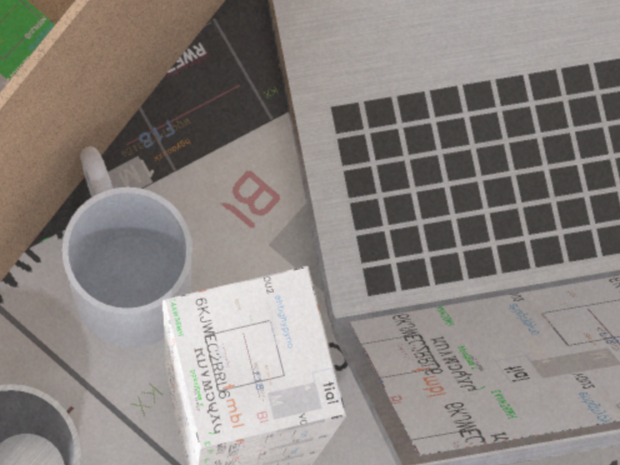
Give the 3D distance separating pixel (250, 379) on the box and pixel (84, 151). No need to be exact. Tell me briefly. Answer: Straight line: 0.22 m.
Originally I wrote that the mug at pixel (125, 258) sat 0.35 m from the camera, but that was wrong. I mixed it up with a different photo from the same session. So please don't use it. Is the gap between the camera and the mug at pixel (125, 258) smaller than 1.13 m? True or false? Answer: true
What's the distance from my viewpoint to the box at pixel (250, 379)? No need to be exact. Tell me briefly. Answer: Roughly 0.73 m from the viewpoint.
